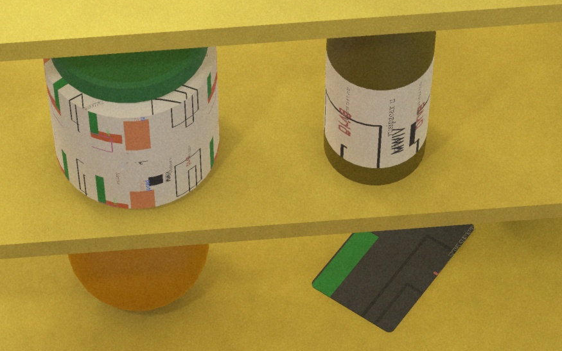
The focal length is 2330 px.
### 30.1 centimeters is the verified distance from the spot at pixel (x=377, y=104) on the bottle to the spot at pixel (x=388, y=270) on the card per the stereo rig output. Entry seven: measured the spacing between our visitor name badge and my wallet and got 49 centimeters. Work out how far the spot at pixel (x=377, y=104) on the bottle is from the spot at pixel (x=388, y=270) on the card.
I get 30.1 centimeters.

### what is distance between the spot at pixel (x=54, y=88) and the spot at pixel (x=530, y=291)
I get 44.7 centimeters.

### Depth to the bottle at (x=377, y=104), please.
The camera is 143 centimeters from the bottle at (x=377, y=104).

